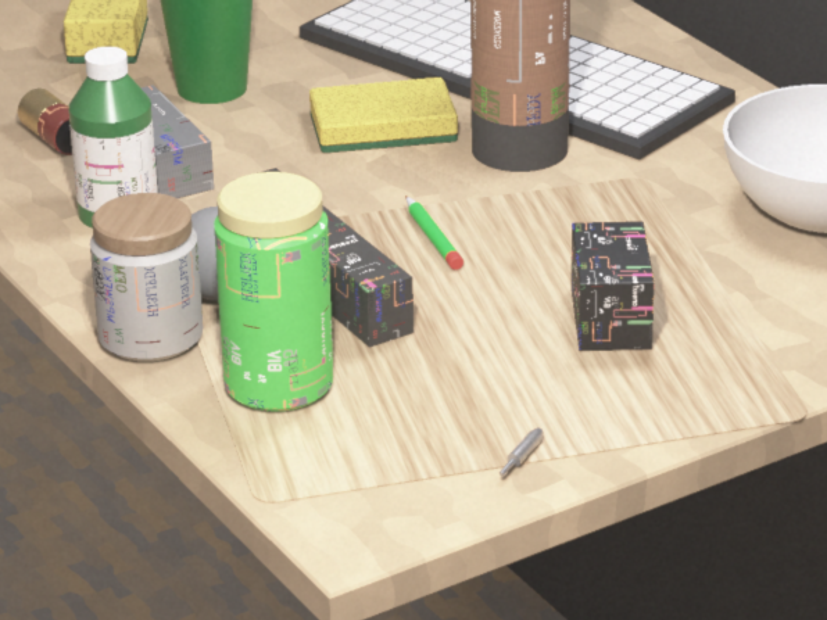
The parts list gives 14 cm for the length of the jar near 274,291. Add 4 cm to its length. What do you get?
It works out to 18 cm.
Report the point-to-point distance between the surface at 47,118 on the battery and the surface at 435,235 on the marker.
30 cm
